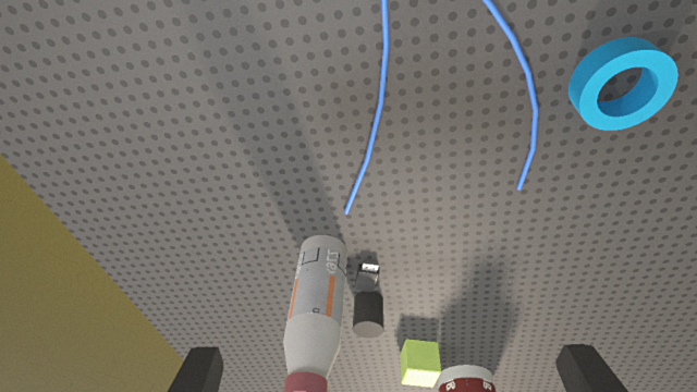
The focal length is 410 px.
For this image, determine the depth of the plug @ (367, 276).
~378 millimetres

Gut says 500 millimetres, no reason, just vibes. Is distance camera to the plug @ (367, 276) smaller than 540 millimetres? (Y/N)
Y

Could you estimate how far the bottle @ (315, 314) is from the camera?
~300 millimetres

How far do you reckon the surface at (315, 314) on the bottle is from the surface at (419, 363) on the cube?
~203 millimetres

